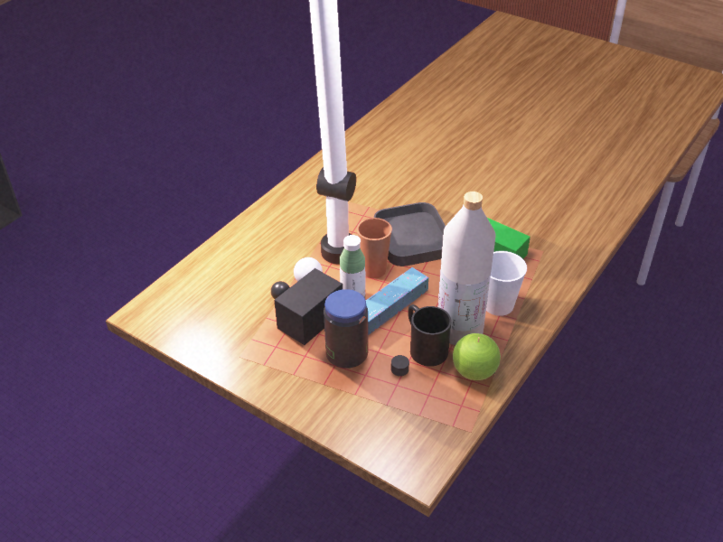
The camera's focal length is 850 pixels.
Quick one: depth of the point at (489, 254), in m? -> around 1.44 m
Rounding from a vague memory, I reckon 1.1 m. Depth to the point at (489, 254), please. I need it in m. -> around 1.44 m
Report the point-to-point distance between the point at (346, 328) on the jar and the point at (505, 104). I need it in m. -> around 0.99 m
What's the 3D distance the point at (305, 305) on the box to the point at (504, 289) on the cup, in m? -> around 0.37 m
